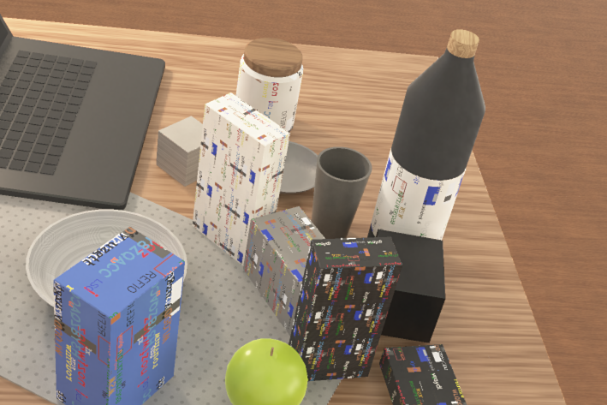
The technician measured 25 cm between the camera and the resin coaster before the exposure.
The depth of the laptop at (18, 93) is 125.7 cm.
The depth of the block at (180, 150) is 116 cm.
